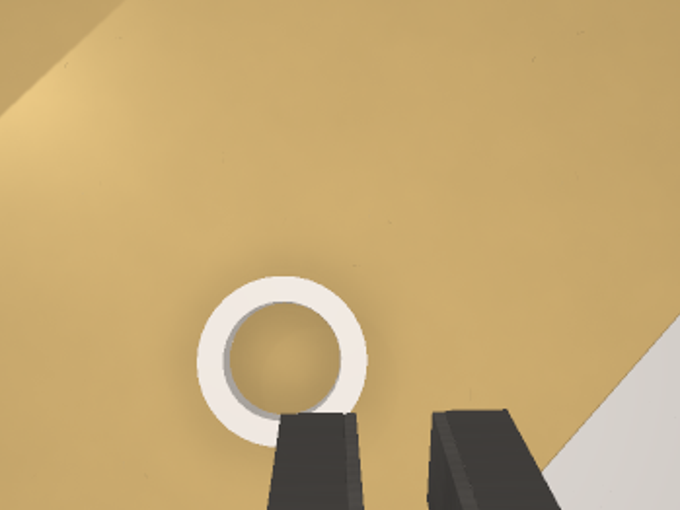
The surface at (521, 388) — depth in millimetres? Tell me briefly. 361 millimetres.
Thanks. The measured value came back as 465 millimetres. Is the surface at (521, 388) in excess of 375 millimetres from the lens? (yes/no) Yes
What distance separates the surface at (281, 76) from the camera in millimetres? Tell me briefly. 500 millimetres from the camera.
